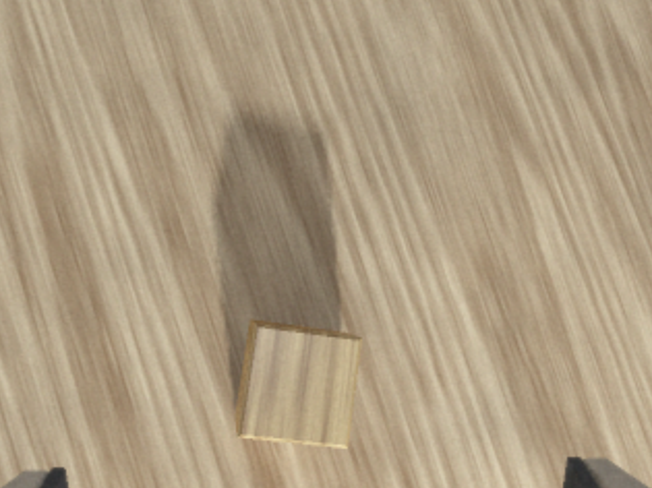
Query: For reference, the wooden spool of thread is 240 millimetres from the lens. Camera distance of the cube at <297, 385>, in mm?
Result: 198 millimetres.
